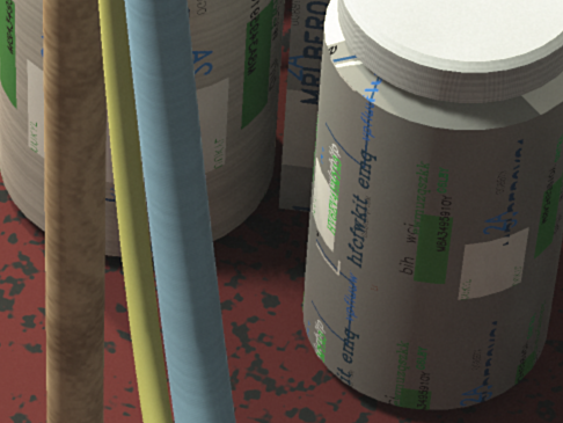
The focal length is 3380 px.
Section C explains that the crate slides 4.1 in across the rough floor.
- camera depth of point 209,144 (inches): 37.4
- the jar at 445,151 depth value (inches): 34.2
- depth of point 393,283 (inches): 35.8
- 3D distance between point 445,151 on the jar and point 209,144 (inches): 4.1
